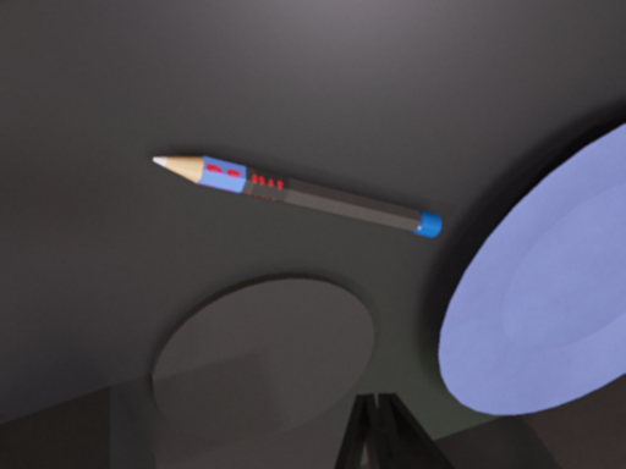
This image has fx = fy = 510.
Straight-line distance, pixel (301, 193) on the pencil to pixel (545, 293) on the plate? 151 mm
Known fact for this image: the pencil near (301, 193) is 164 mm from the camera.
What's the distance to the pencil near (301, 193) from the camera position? 164 mm
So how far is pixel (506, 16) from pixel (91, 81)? 127 mm
